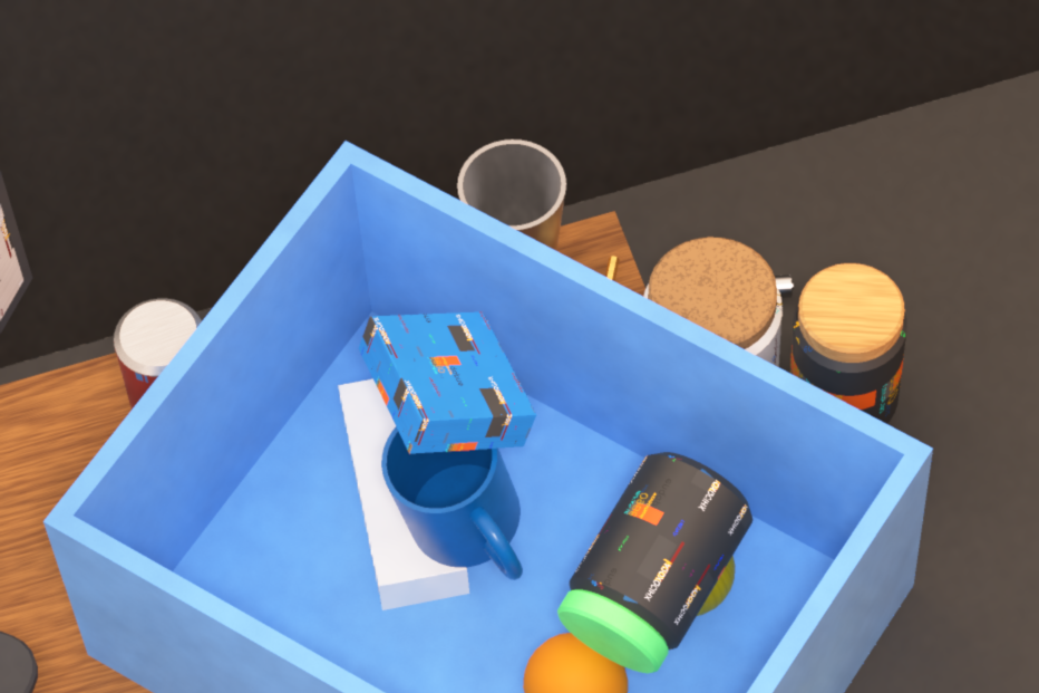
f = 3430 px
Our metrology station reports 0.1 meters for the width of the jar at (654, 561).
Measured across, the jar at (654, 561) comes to 0.1 meters.
